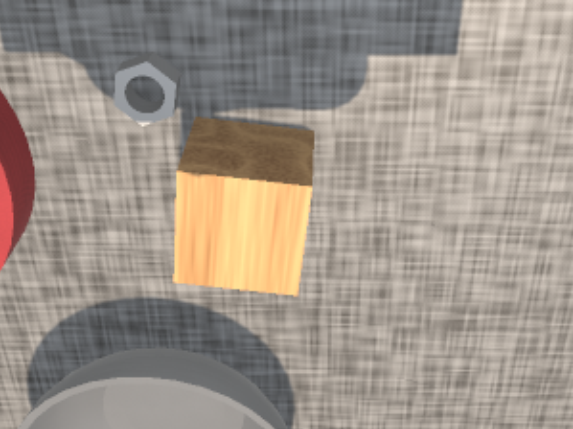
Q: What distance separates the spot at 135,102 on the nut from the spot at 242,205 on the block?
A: Close to 55 mm.
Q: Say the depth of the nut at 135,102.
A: I'd estimate 265 mm.
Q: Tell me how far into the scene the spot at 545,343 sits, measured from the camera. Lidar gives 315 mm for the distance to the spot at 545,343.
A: That's 315 mm.
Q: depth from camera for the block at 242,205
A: The depth is 242 mm.
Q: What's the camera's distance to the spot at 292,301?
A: That's 310 mm.
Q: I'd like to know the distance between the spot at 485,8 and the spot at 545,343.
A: 140 mm
